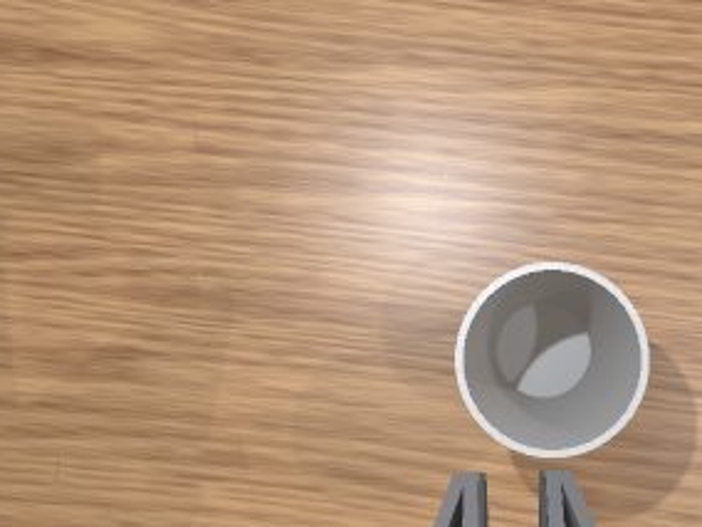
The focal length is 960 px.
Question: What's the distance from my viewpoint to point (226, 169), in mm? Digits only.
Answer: 505

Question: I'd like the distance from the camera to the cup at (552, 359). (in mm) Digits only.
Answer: 467

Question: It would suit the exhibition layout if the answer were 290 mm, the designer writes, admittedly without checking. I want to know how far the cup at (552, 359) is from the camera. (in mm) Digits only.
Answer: 467

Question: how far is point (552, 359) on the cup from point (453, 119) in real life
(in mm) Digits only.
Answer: 132

